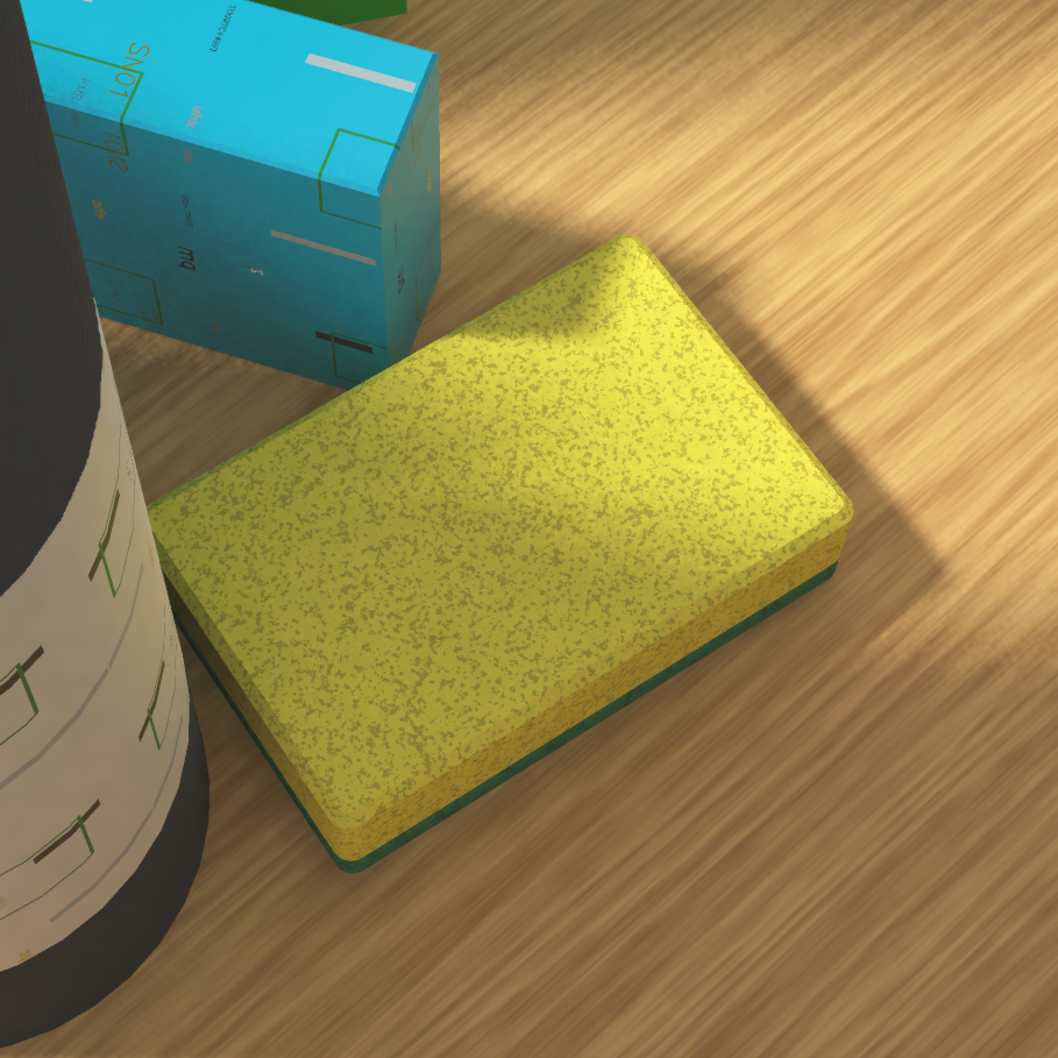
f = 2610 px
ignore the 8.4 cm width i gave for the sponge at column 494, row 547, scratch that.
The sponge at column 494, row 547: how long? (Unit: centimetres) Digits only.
10.9
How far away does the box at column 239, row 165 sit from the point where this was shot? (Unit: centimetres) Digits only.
43.2
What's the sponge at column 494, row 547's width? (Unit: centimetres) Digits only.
7.3
